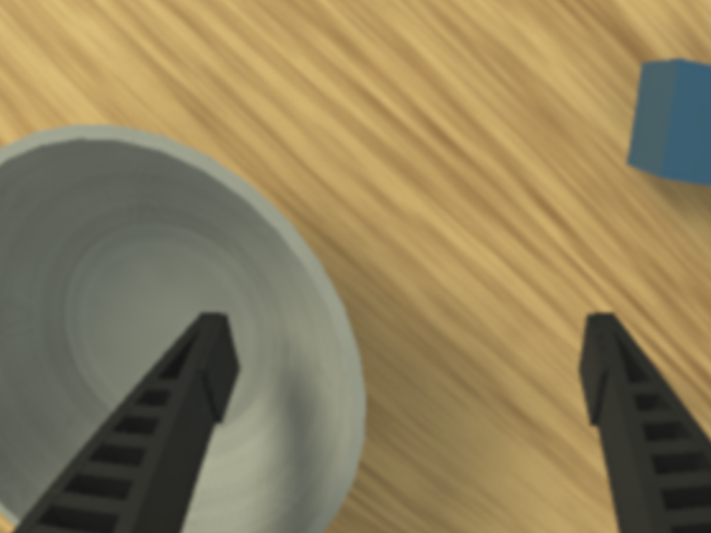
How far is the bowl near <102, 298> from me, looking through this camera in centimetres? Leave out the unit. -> 17.9
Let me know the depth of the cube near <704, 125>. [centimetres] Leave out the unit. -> 13
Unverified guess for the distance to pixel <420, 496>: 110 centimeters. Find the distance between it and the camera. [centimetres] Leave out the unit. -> 18.9
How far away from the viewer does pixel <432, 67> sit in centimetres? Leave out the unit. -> 15.9
